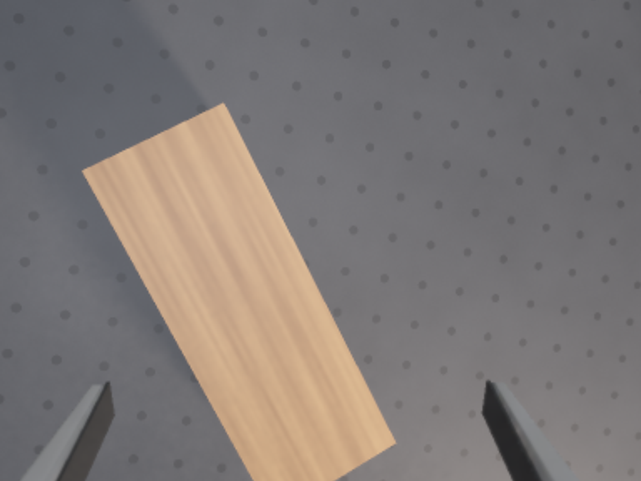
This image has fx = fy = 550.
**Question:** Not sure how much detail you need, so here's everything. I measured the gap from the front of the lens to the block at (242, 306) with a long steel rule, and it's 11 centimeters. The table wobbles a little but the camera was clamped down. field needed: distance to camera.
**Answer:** 11 centimeters.

